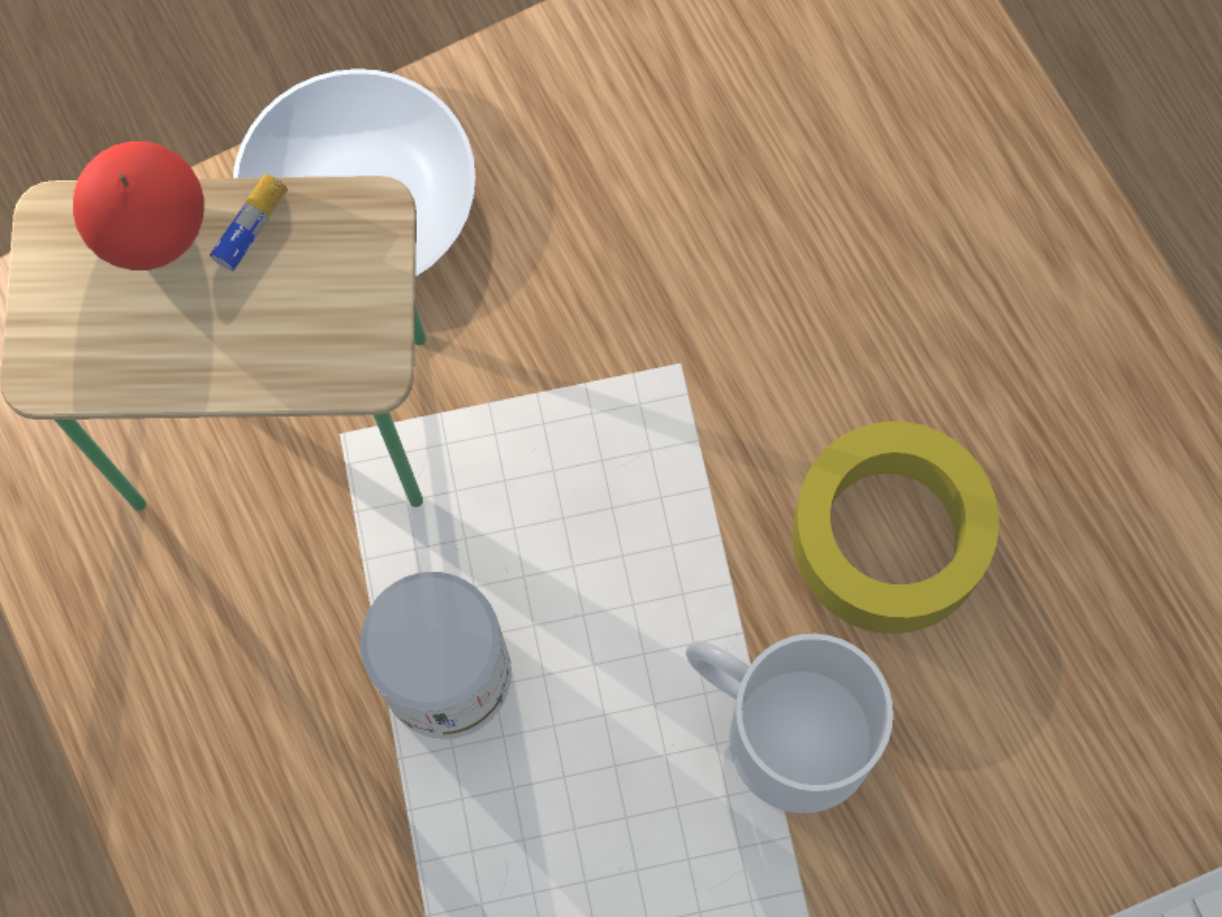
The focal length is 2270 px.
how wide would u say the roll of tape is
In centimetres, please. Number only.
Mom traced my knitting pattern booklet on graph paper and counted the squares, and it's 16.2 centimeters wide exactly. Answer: 11.1
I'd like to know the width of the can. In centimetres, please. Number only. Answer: 7.1
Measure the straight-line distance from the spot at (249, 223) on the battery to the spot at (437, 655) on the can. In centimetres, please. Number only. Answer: 24.9
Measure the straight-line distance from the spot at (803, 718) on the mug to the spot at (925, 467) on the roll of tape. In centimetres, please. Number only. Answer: 15.9
